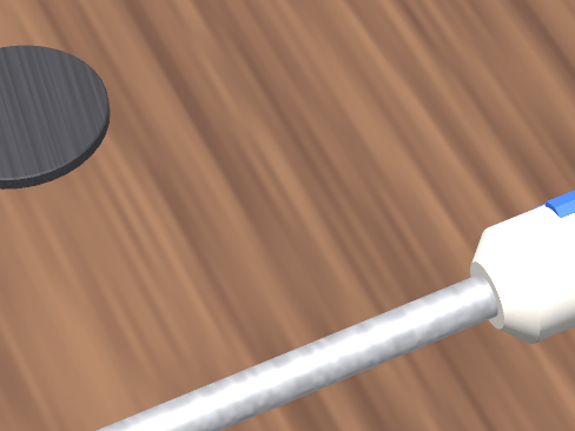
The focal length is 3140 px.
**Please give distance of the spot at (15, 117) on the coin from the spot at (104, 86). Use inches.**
About 0.5 in

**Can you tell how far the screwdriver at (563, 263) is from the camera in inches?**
About 14 in

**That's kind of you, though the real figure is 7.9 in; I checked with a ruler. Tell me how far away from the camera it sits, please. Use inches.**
7.9 in

